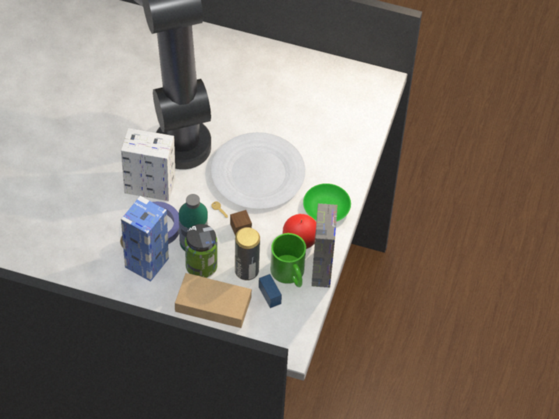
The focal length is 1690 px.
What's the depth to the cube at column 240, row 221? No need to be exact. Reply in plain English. Close to 3.7 metres.
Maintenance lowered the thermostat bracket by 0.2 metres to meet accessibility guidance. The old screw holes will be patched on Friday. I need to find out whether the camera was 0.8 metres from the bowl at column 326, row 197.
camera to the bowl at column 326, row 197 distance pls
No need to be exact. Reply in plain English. It's 3.8 metres away.
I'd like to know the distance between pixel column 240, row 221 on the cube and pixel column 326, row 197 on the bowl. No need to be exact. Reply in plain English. Approximately 0.2 metres.
